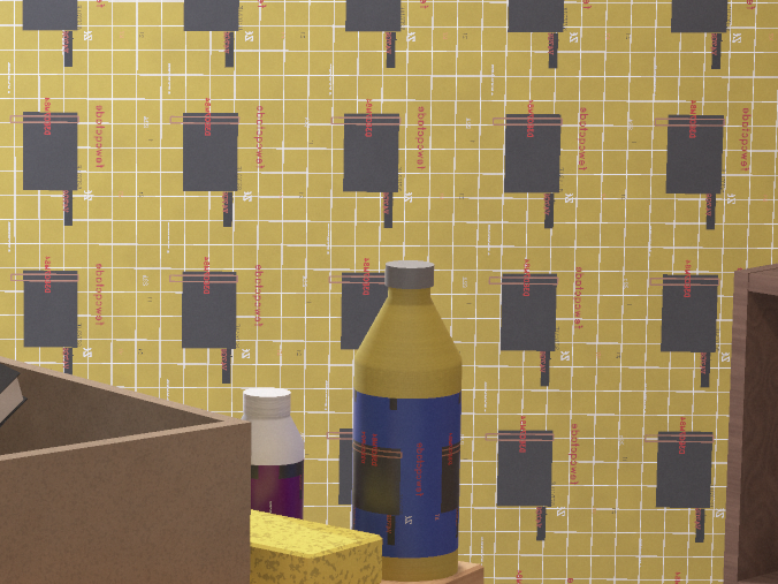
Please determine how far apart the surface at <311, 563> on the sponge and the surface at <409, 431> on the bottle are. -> I get 0.12 meters.
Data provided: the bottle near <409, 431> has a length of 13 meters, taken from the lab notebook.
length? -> Roughly 0.2 meters. The 13 meters figure must have the wrong number or unit.
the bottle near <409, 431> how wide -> Roughly 0.07 meters.
